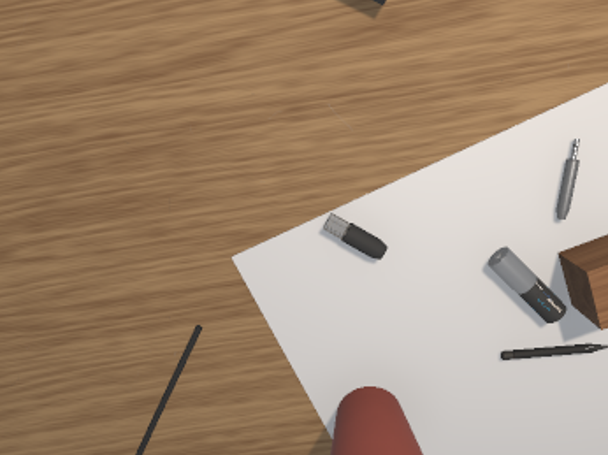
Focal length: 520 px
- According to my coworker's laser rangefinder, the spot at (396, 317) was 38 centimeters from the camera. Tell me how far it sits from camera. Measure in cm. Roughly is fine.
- 38 centimeters
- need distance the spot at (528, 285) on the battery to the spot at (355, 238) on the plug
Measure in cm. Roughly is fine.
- about 12 centimeters
